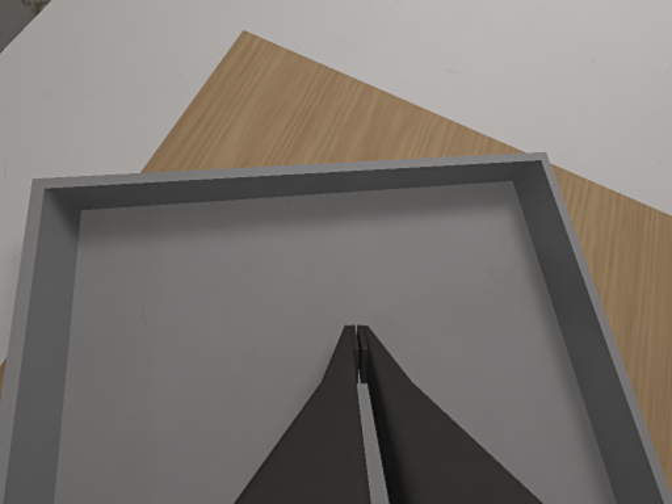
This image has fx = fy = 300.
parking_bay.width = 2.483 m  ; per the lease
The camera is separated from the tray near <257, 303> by 0.14 m.
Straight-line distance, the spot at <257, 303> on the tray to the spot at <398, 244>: 0.077 m.
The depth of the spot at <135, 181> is 0.126 m.
